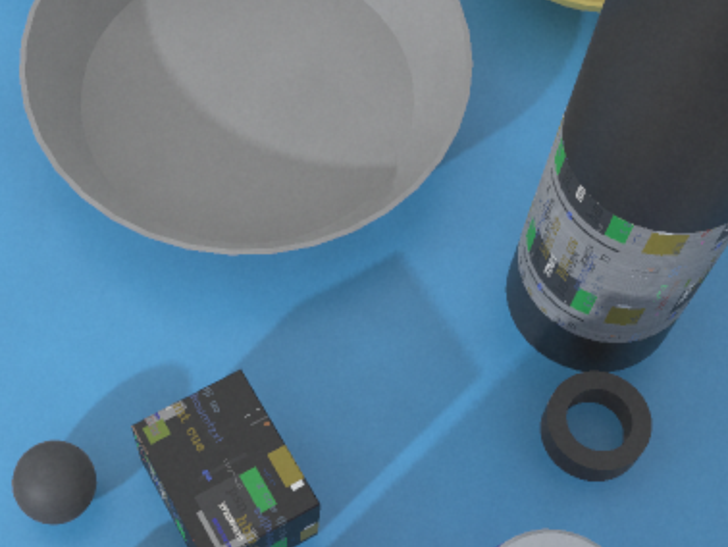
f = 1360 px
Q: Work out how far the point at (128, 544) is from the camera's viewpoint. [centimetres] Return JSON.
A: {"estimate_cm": 64.9}
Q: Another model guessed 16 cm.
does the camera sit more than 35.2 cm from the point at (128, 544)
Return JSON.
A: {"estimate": true}
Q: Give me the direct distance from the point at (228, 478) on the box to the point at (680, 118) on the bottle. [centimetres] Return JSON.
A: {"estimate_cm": 25.7}
